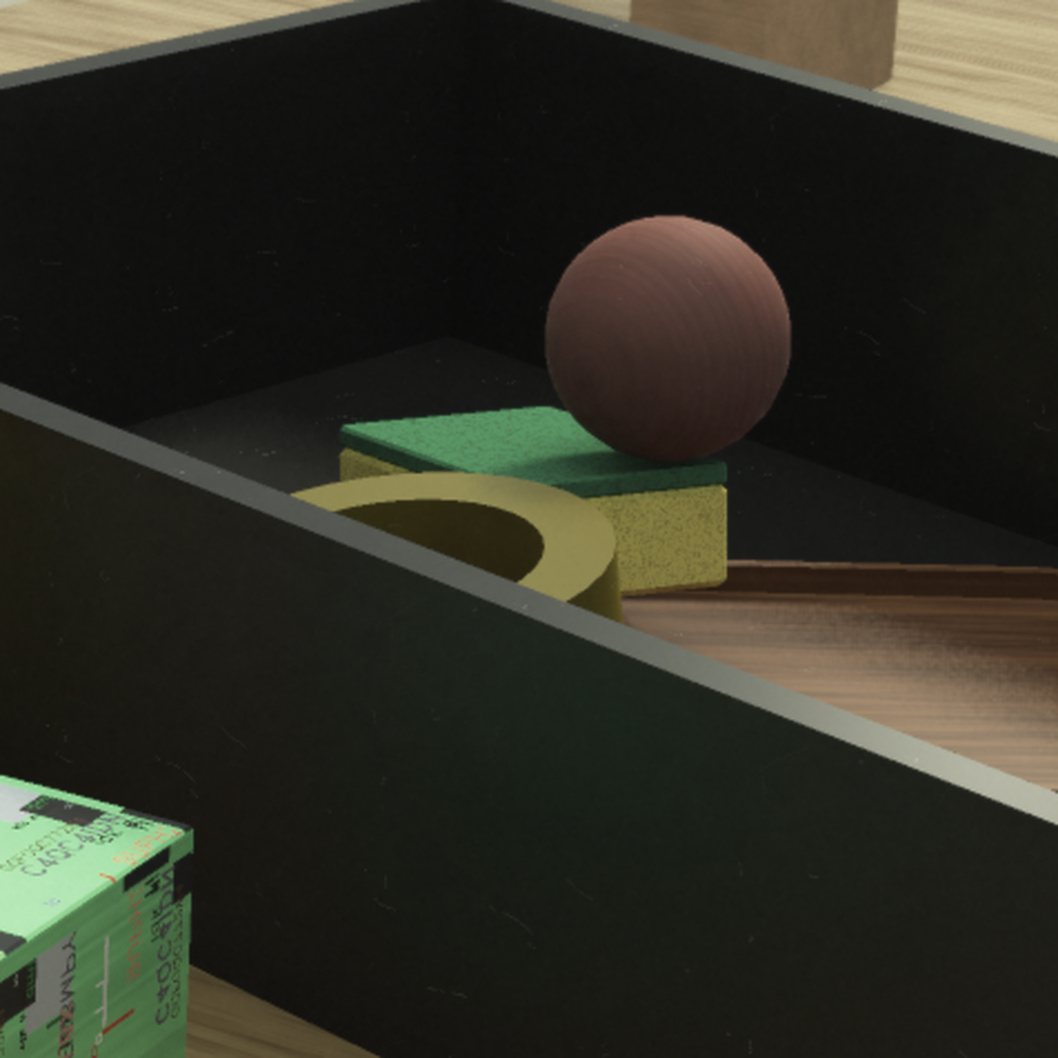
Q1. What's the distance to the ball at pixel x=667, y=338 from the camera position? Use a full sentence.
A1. The ball at pixel x=667, y=338 has a depth from the camera of 1.3 meters.

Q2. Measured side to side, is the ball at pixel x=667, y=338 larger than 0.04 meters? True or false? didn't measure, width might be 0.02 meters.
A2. true

